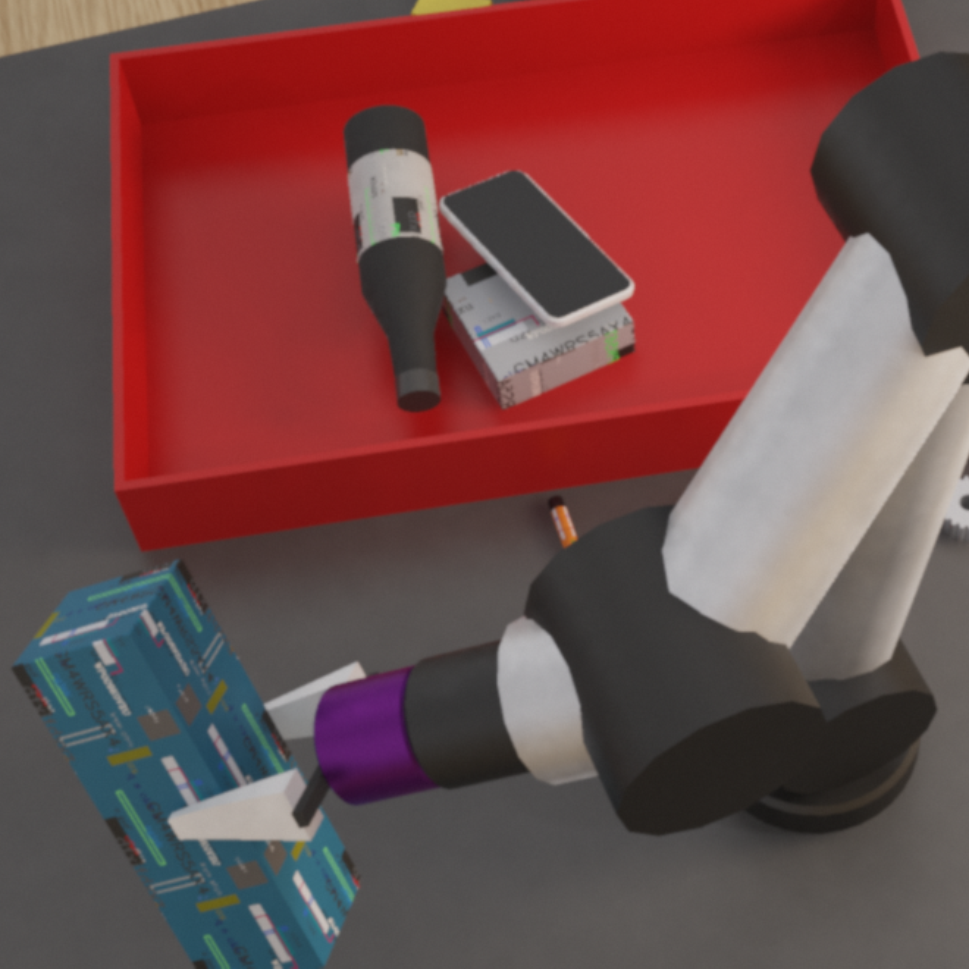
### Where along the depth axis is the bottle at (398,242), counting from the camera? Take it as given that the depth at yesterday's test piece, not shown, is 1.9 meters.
The bottle at (398,242) is at a depth of 1.4 meters.

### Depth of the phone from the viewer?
The phone sits 1.5 meters from the camera.

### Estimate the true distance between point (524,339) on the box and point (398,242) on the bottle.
A straight line from point (524,339) on the box to point (398,242) on the bottle would be 0.1 meters long.

